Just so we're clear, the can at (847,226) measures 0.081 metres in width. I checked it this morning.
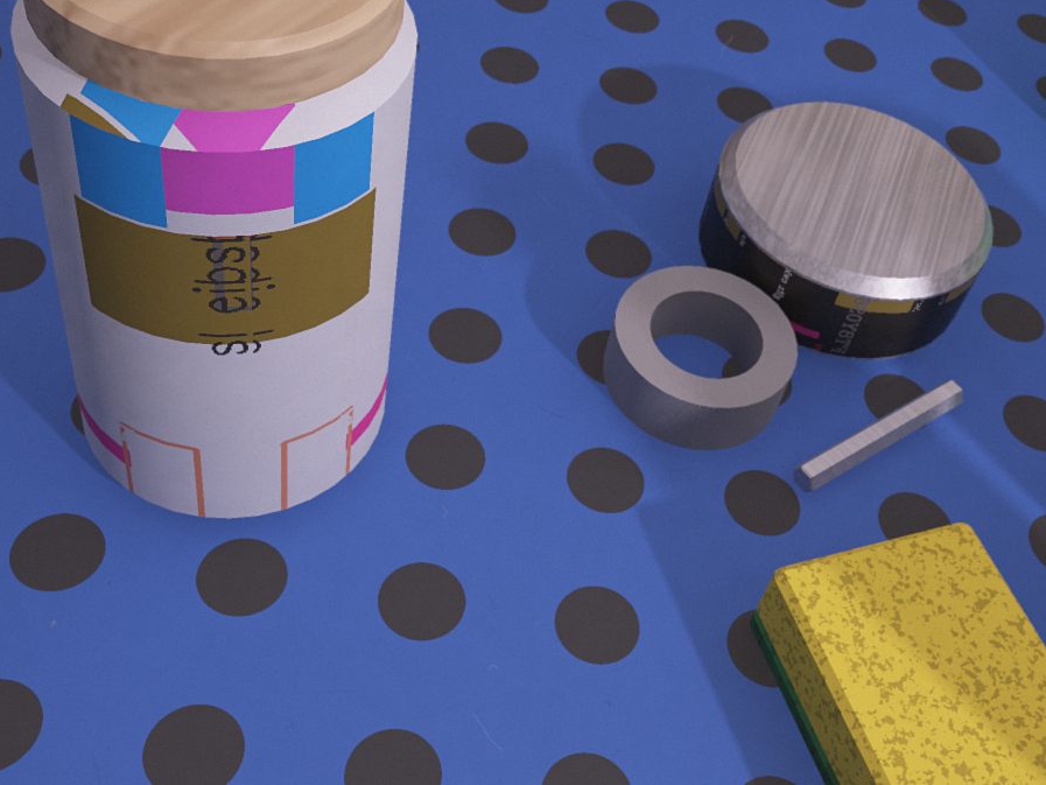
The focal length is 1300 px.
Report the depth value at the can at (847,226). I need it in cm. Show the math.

Real span ~ 8.1 cm (your figure)
Edges: (719, 161), (964, 297)
Span in pixels = sqrt((964 - 719)**2 + (297 - 161)**2) = 280 px
Distance from the camera = focal length * real span / span in pixels = 1300 * 8.1 / 280 = 37.6 cm
